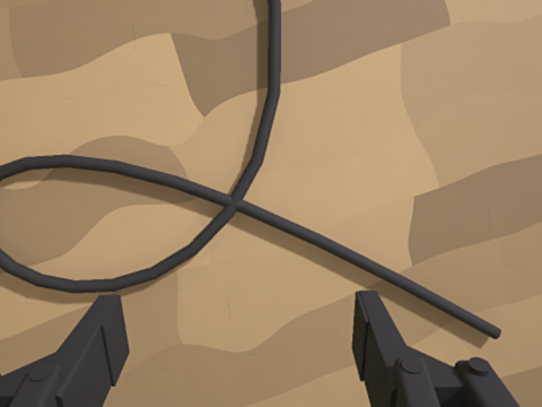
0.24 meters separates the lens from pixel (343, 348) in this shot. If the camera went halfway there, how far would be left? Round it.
0.12 meters

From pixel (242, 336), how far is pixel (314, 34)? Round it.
0.16 meters

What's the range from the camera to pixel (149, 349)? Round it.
0.24 meters

